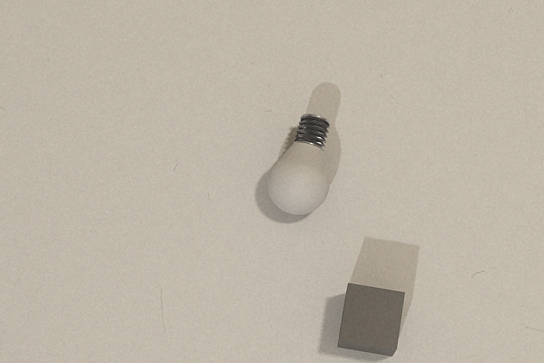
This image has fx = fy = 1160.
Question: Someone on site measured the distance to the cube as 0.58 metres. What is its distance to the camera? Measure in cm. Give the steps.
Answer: Distance from the camera: about 58.0 cm (your figure)
No estimate is needed, so the answer is 58.0 cm.
